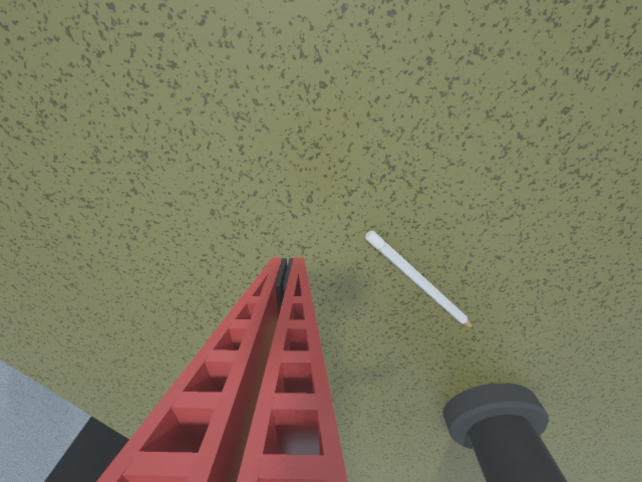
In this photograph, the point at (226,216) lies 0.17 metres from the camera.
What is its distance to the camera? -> 0.17 metres
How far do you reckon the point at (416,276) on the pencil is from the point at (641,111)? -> 0.141 metres
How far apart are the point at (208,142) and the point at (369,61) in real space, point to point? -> 0.094 metres
